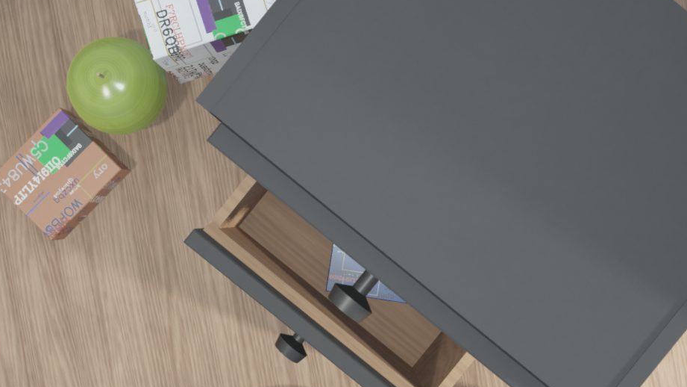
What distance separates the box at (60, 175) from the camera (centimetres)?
56.2
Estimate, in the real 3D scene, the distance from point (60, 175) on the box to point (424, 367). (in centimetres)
35.3
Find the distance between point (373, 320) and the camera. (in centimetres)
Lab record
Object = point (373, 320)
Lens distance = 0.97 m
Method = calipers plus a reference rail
97
